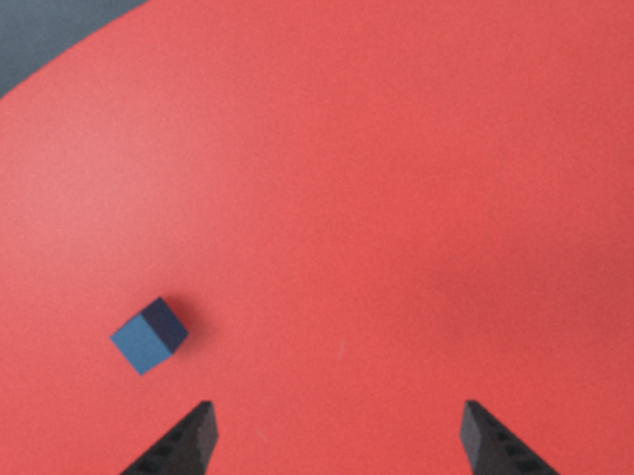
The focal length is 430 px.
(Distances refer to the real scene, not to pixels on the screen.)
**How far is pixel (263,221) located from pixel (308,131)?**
about 2.2 inches

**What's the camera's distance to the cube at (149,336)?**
about 8.8 inches

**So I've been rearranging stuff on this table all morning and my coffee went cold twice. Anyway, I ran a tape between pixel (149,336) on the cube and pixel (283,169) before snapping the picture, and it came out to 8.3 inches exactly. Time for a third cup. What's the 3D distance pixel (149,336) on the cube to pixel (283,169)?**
8.3 inches

